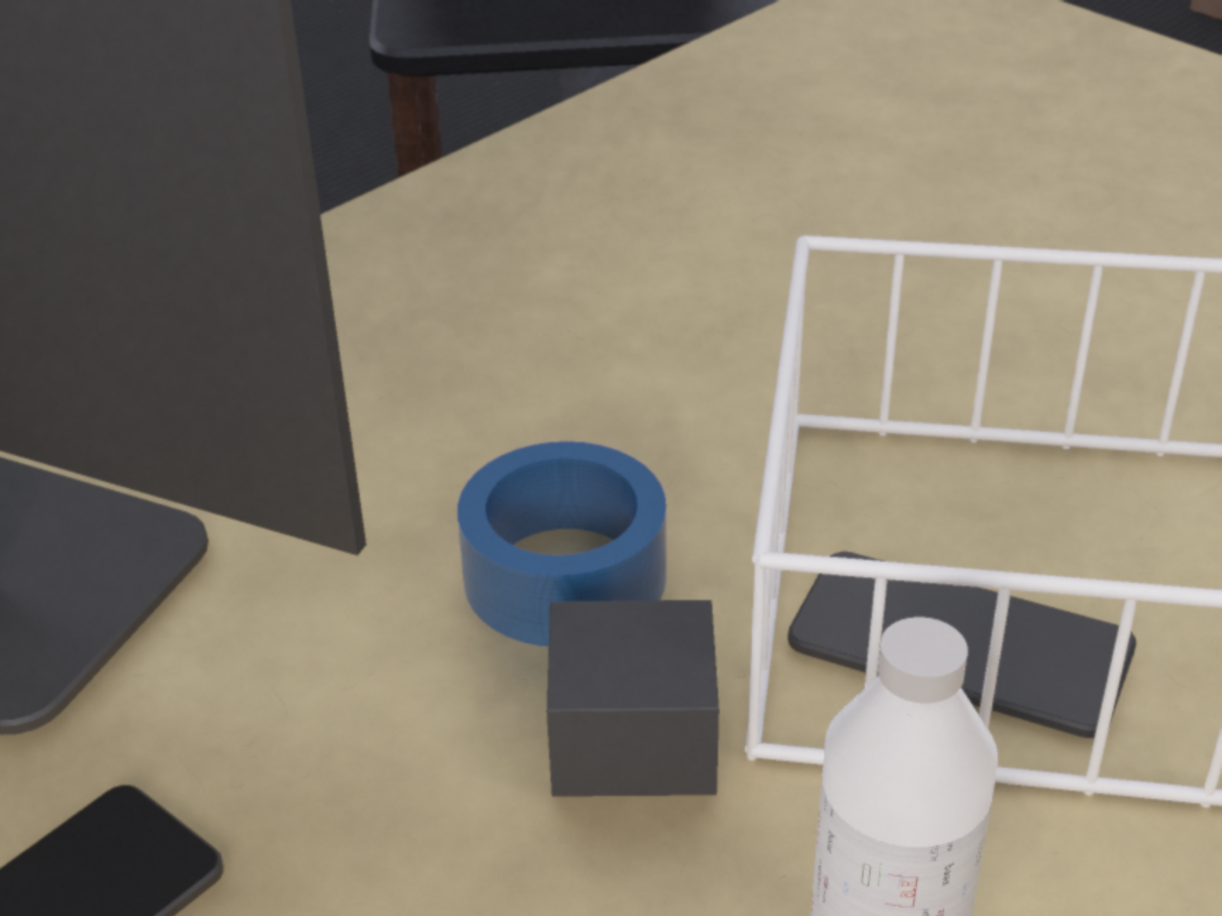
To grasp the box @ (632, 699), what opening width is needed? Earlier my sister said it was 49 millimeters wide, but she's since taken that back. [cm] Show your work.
Depth ≈ 78.4 cm
Edges: (548, 699), (717, 697)
Size in pixels = √((717 − 548)² + (699 − 697)²) = 169 px
Focal length ≈ 1810 px
True size = depth × size in pixels ÷ focal length = 78.4 × 169 ÷ 1810 = 7.3 cm
